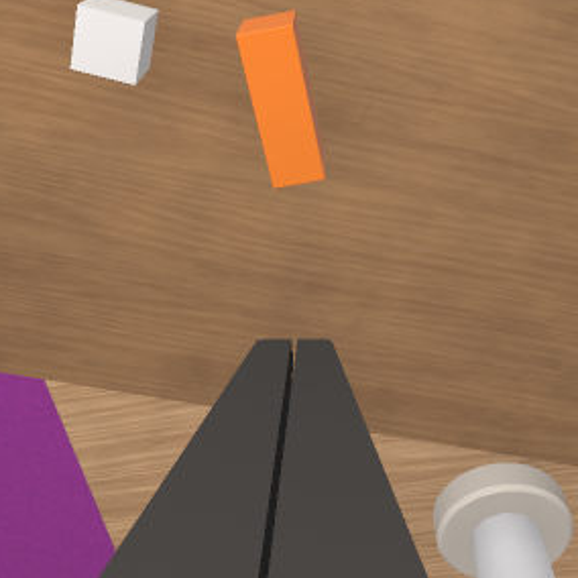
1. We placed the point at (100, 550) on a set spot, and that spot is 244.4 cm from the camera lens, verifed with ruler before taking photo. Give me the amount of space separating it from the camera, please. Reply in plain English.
The point at (100, 550) has a depth from the camera of 244.4 cm.
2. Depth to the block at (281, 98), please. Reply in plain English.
The block at (281, 98) has a depth from the camera of 41.4 cm.
